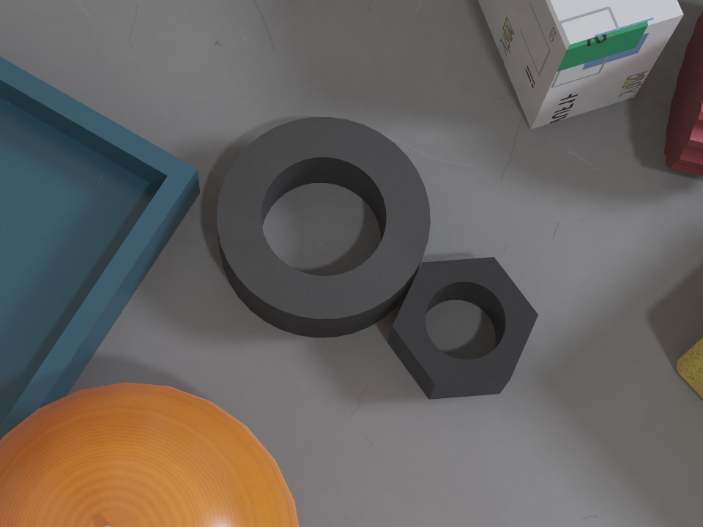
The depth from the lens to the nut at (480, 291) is 375 millimeters.
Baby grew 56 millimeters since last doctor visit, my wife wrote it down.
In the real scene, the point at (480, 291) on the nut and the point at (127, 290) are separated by 91 millimeters, point to point.
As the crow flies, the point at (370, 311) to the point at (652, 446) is 81 millimeters.
